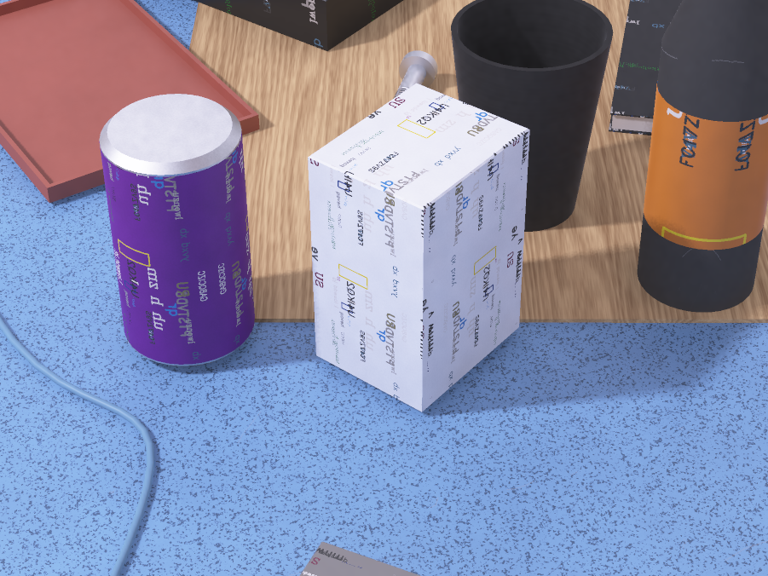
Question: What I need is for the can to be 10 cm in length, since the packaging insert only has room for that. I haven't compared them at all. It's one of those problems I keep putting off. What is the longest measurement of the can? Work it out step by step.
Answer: Depth ≈ 80.8 cm
Endpoints: (167, 95), (189, 365)
Size in the image = √((189 − 167)² + (365 − 95)²) = 271 px
Focal length ≈ 1680 px
Physical size = depth × size in the image ÷ focal length = 80.8 × 271 ÷ 1680 = 13.0 cm
